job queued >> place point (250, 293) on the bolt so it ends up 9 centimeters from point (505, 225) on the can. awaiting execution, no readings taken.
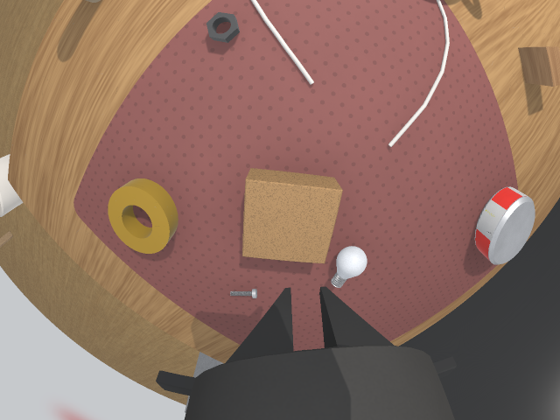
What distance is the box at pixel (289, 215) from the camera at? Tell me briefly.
15 centimeters, roughly.

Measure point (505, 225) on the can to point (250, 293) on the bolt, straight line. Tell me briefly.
Around 27 centimeters, point to point.

